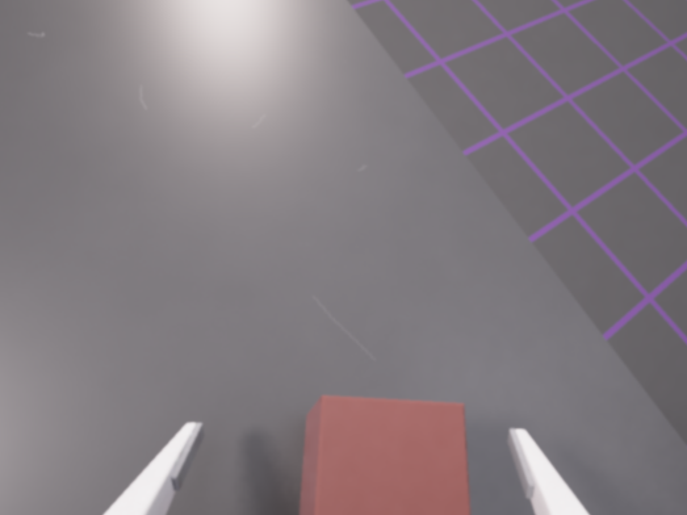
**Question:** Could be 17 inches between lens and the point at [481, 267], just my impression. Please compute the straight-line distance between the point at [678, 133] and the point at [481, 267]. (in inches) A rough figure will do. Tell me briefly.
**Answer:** The point at [678, 133] and the point at [481, 267] are 6 inches apart.

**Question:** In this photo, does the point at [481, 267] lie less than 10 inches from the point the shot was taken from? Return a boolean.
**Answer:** true

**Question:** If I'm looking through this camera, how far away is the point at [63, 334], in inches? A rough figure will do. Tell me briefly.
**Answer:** In camera coordinates, the point at [63, 334] has a depth of 6 inches.

